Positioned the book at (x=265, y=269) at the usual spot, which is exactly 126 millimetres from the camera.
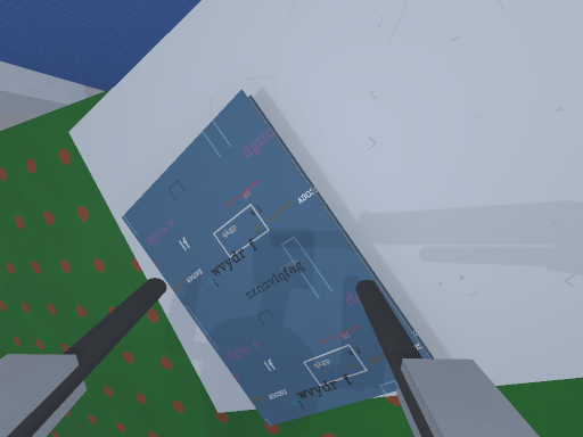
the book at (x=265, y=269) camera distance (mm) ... 126
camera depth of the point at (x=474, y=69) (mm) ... 90
